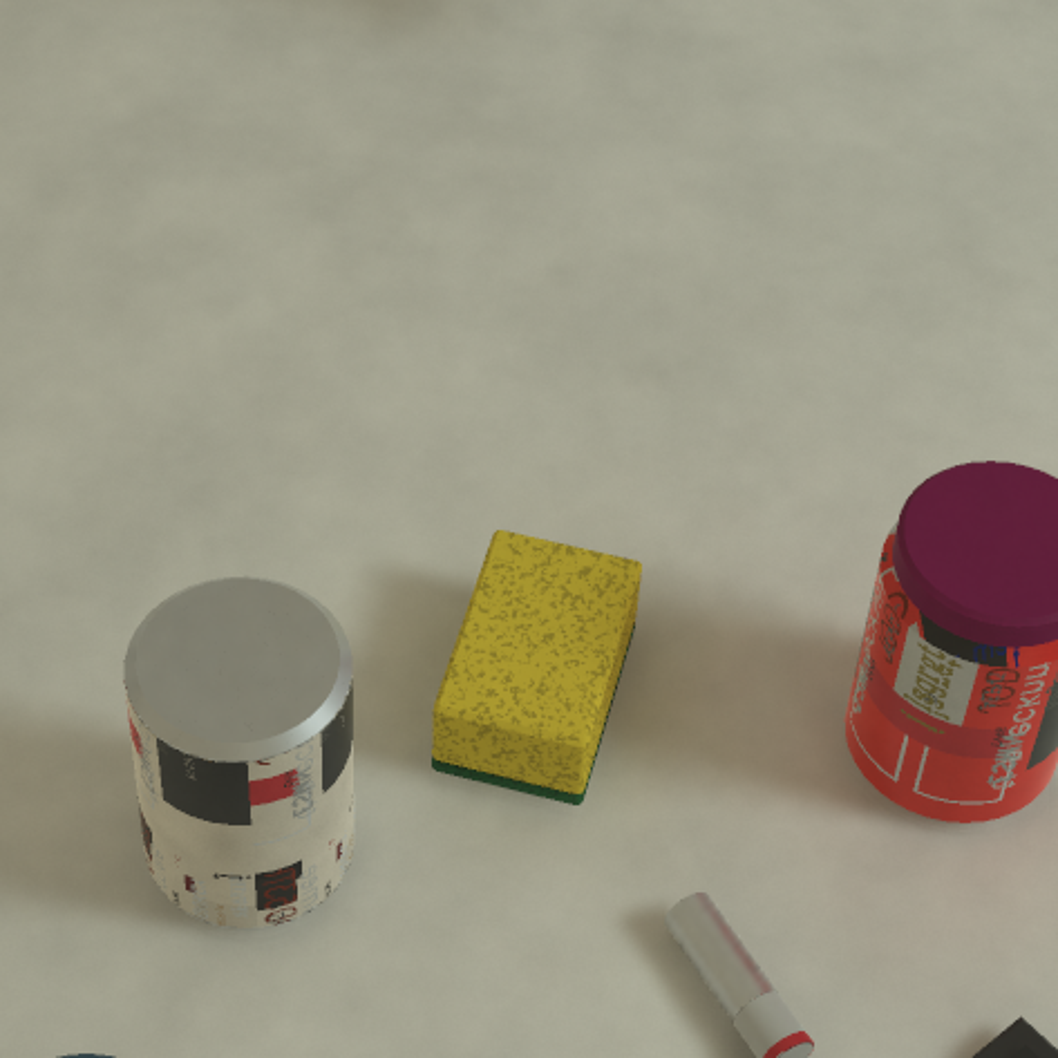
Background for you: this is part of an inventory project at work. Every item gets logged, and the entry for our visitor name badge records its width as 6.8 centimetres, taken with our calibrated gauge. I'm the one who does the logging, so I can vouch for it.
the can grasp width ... 7.2 centimetres
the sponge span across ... 5.8 centimetres
